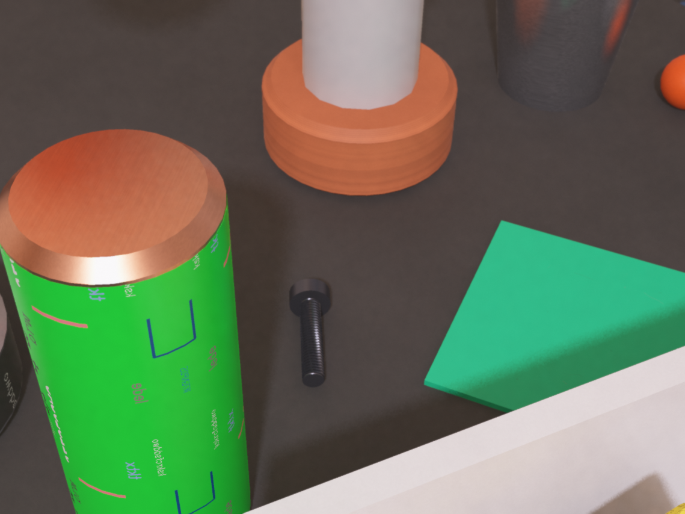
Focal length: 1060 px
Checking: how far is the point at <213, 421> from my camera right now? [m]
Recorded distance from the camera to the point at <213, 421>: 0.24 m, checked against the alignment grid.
0.24
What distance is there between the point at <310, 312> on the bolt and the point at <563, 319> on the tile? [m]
0.08
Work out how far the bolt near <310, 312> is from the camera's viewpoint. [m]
0.33
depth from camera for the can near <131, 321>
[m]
0.2
